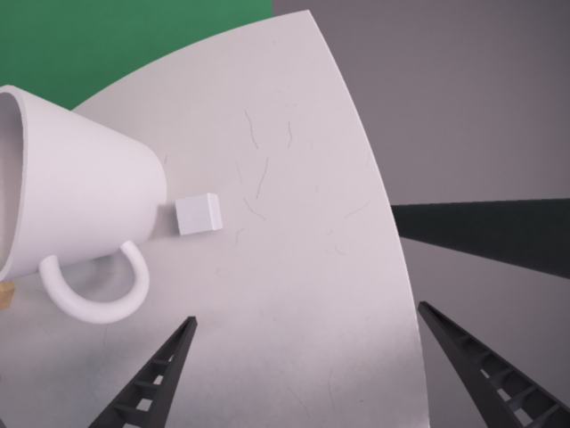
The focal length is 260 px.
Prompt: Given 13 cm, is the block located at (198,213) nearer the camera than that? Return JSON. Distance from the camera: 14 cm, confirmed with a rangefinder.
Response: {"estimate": false}

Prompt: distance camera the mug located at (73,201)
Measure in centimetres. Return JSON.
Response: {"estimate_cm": 7.7}

